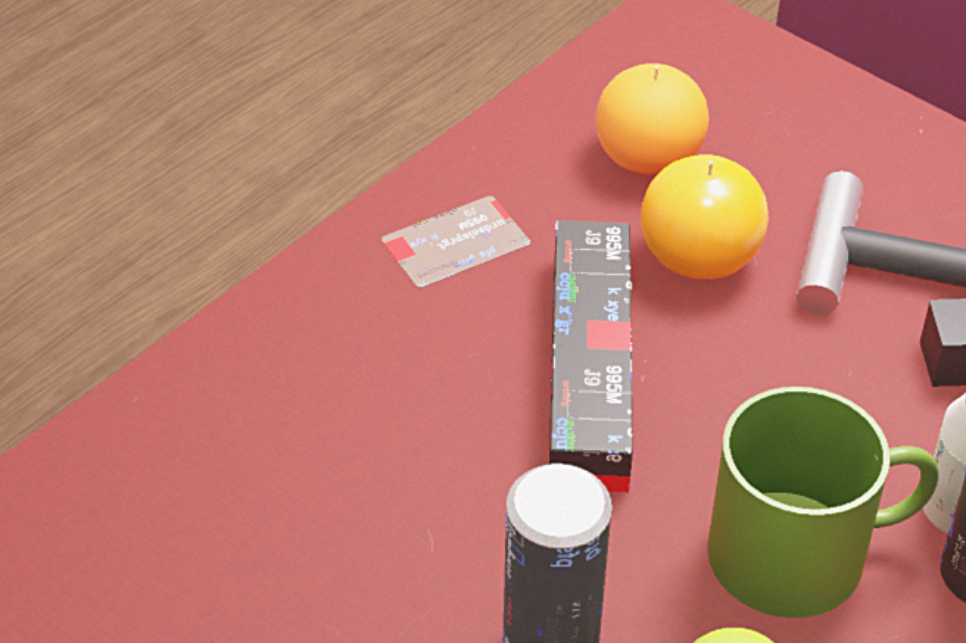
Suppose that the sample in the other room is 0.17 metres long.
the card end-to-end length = 0.085 metres.
